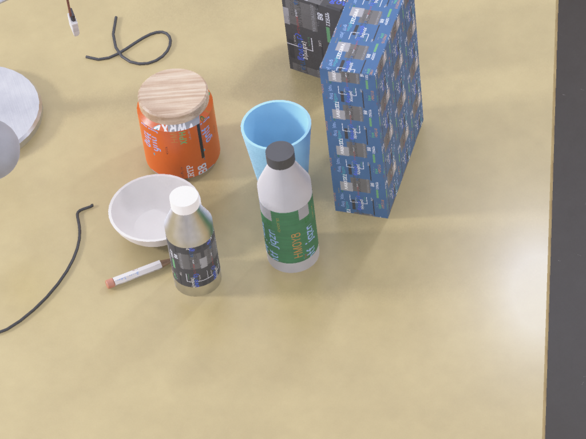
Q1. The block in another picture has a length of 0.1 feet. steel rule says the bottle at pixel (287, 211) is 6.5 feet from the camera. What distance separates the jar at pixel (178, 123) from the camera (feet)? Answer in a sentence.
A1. The camera is separated from the jar at pixel (178, 123) by 6.8 feet.

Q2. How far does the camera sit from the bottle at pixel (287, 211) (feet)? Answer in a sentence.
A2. Measured from the camera, the bottle at pixel (287, 211) is 6.5 feet away.

